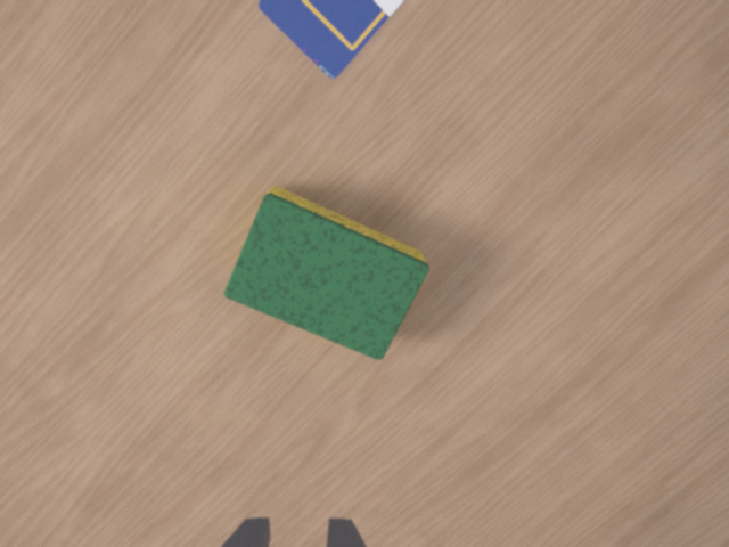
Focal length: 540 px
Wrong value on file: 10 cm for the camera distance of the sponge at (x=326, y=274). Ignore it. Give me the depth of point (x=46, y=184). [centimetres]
30.4 cm
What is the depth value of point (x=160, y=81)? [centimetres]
29 cm
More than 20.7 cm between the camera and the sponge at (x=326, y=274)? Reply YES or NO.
YES
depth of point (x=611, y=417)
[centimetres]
36.2 cm
